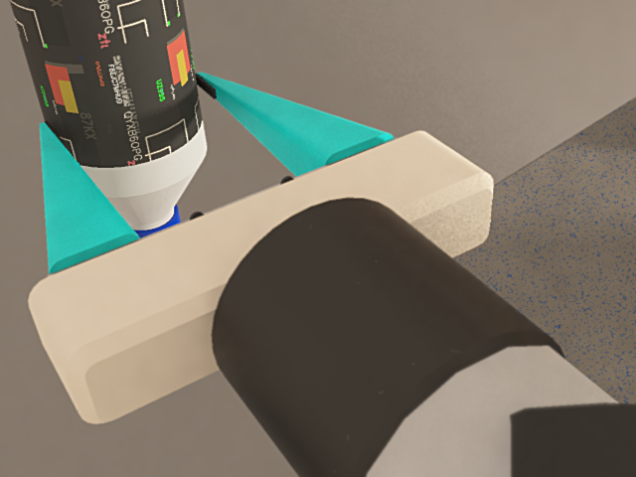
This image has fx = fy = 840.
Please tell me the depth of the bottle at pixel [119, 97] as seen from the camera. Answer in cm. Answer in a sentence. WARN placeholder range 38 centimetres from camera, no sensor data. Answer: The distance from the camera to the bottle at pixel [119, 97] is 33 centimetres.
